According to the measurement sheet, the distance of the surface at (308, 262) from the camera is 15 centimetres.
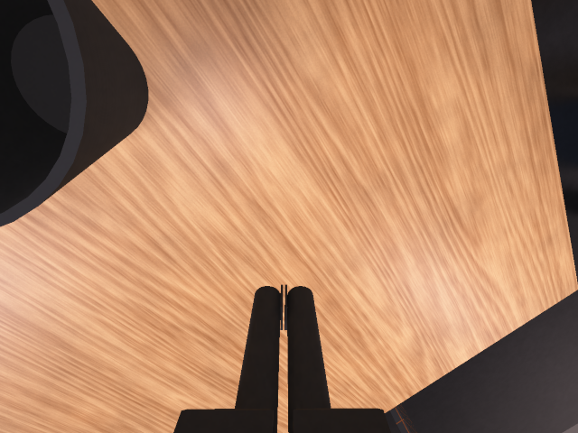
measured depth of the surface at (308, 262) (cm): 15
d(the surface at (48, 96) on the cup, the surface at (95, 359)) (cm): 13.7
